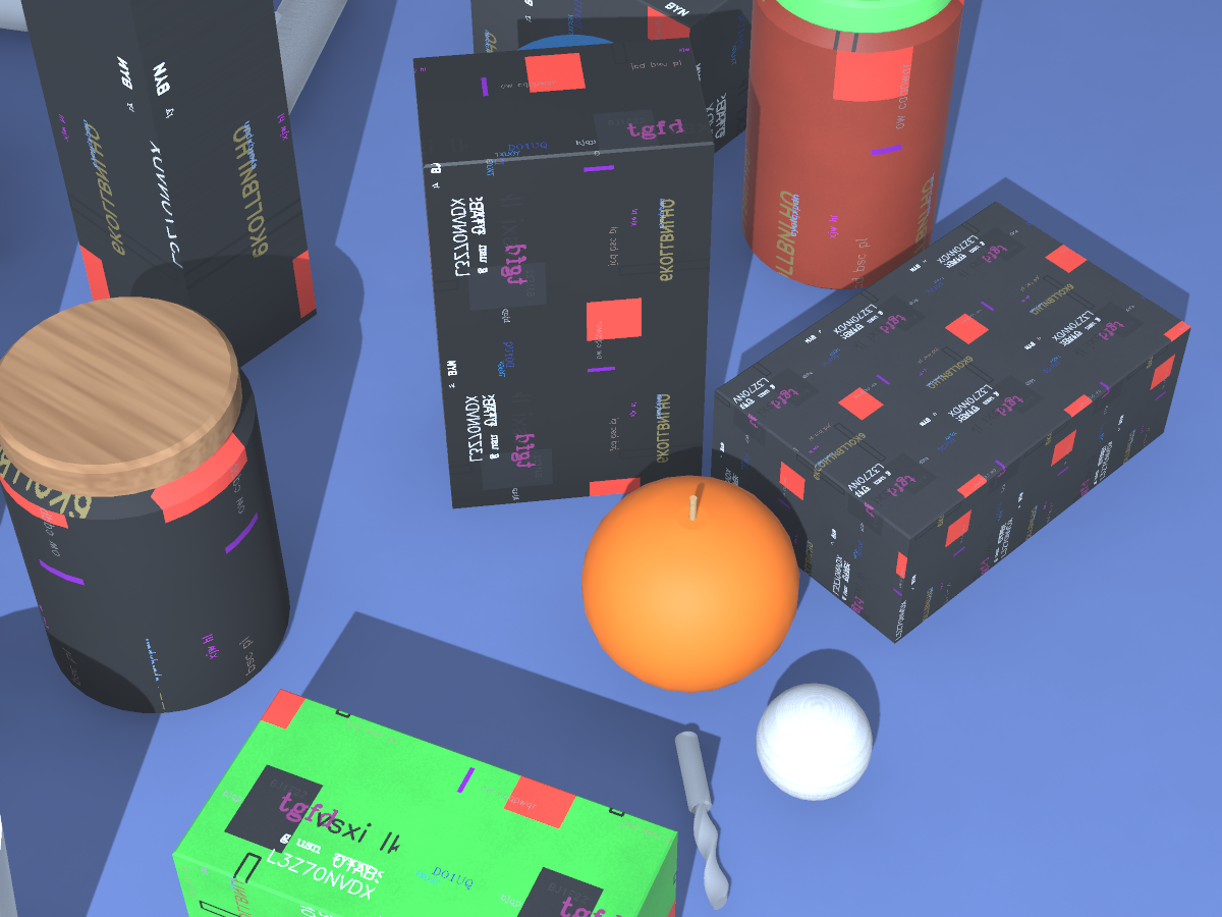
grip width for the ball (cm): 3.9
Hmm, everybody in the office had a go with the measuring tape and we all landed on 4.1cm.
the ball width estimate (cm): 4.1
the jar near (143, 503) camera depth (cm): 75.4
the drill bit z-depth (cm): 80.1
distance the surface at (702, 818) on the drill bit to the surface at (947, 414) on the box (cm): 18.4
